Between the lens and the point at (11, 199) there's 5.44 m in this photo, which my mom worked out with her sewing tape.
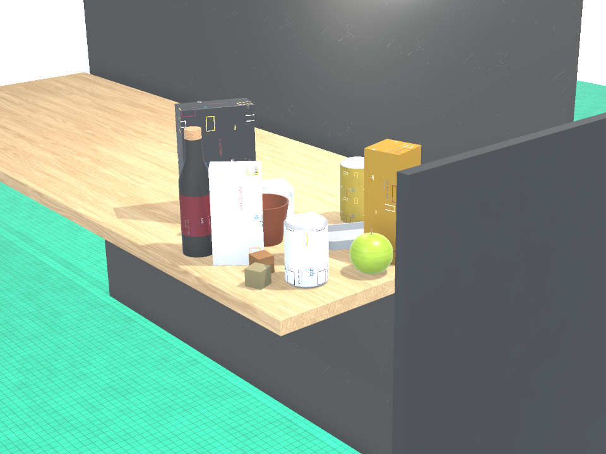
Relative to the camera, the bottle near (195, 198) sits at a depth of 2.12 m.
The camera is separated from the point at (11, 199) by 5.44 m.
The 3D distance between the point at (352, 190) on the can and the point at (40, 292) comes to 2.38 m.
